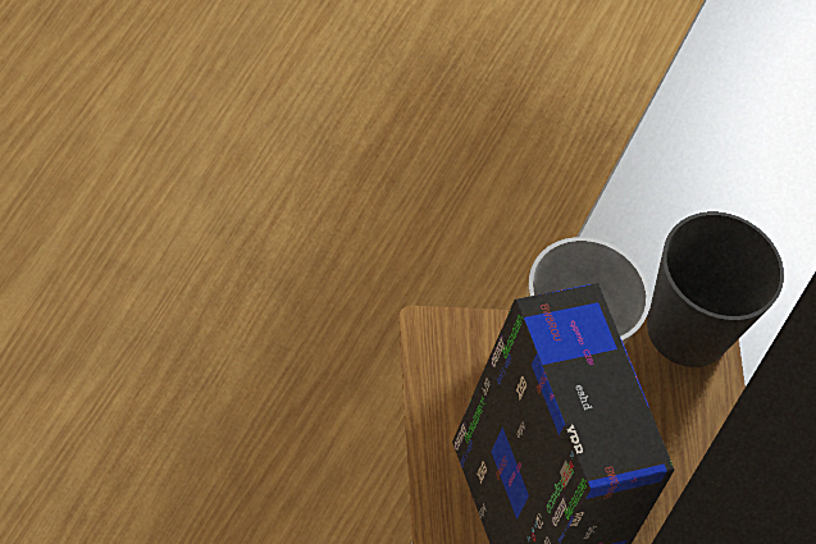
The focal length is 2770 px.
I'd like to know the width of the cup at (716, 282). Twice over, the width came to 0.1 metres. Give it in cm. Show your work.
Real size ≈ 10.0 cm (your figure)
Answer: 10.0 cm
